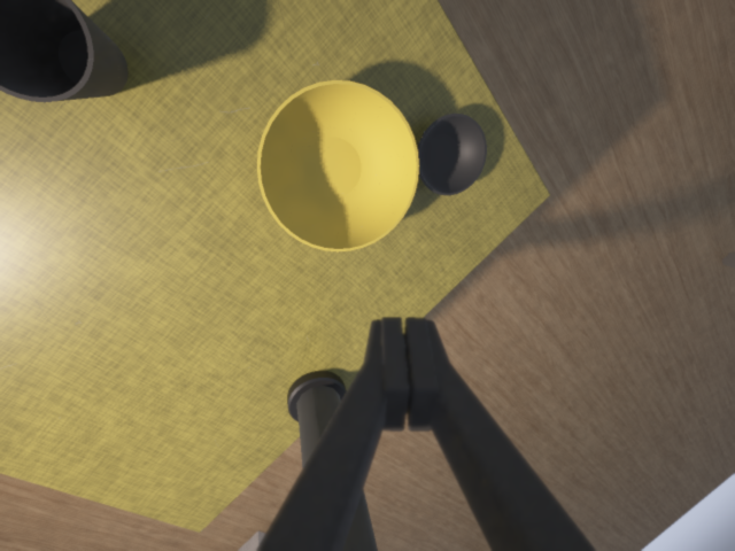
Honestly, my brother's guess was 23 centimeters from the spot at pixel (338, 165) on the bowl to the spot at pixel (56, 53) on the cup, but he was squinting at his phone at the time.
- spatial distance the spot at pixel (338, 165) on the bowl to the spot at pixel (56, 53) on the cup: 27 centimeters
